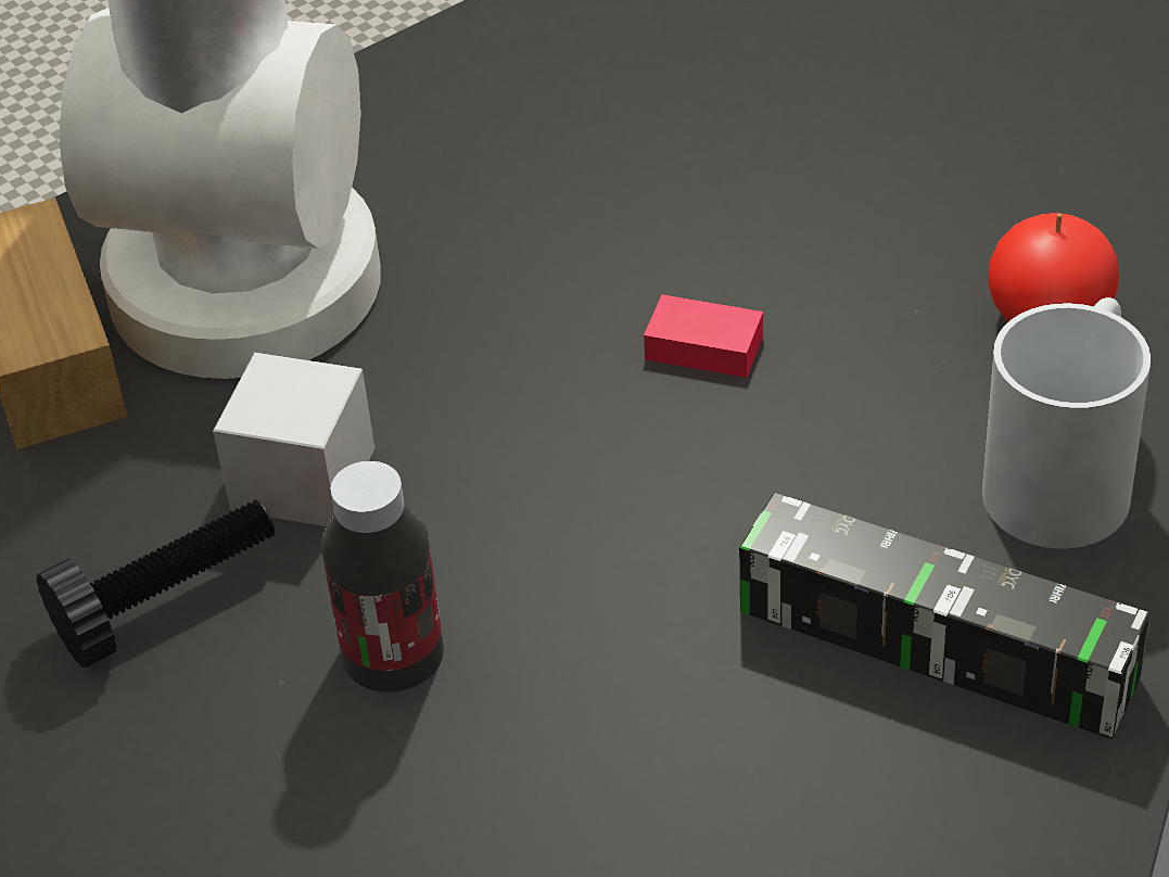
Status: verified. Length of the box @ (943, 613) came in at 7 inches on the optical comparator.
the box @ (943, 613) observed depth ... 42.2 inches
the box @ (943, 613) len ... 7 inches
